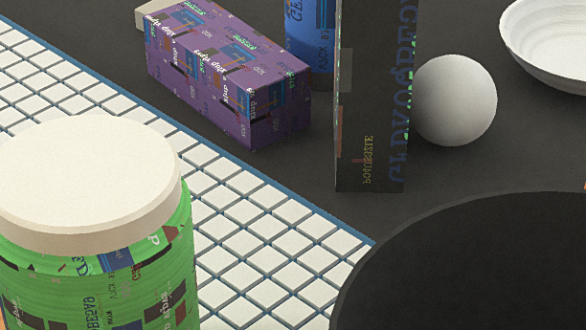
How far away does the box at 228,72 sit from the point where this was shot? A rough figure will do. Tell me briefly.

Roughly 0.72 m from the viewpoint.

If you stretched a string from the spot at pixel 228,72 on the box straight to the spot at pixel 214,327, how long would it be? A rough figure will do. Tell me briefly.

About 0.2 m apart.

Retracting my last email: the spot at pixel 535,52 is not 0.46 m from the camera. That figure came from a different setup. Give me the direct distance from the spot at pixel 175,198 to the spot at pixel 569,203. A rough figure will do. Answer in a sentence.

It comes to 0.18 m.

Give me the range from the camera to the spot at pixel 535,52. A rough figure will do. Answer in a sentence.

I'd estimate 0.81 m.

